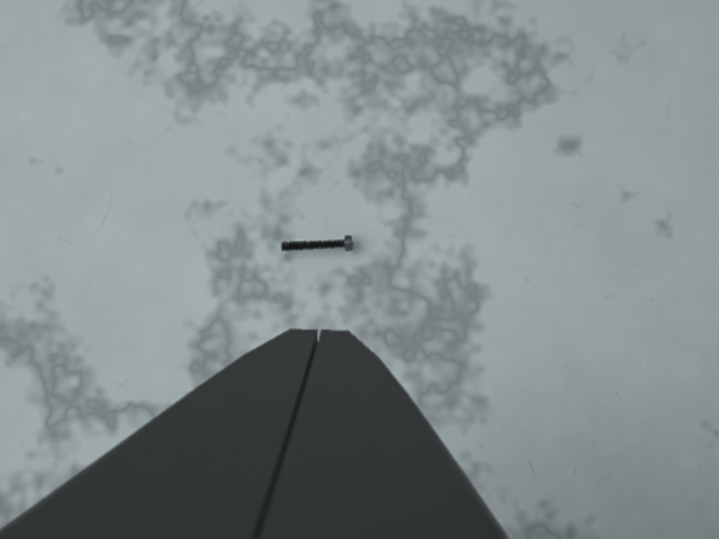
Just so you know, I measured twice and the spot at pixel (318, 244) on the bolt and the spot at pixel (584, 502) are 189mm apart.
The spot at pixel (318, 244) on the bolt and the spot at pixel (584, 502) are 189mm apart.
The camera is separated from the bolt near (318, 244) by 325mm.
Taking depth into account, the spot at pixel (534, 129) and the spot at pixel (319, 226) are 133mm apart.
